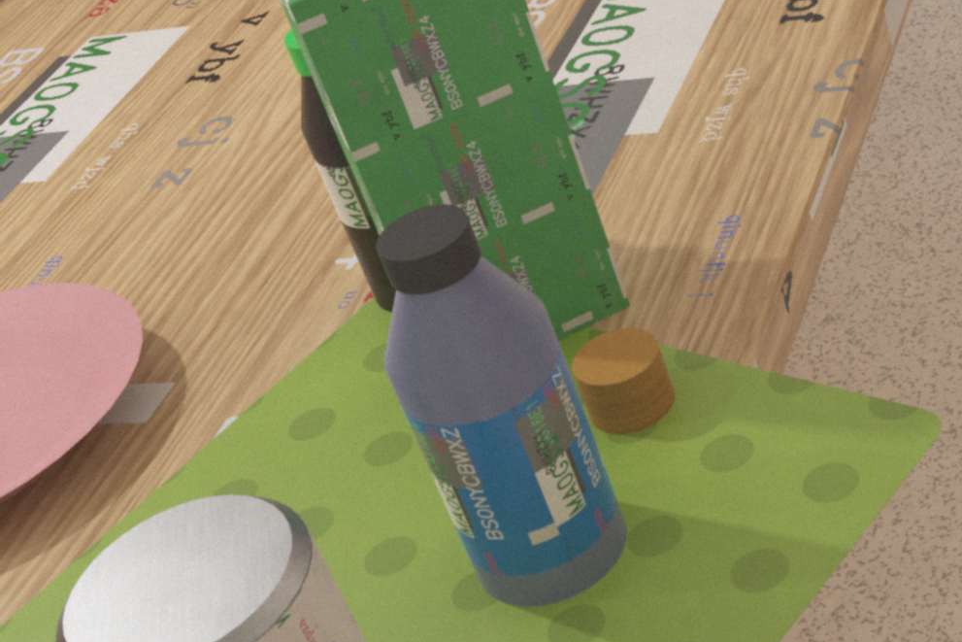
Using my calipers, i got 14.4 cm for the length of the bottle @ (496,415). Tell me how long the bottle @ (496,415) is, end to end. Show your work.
Physical span ≈ 14.4 cm, as given
No estimate is needed, so the answer is 14.4 cm.
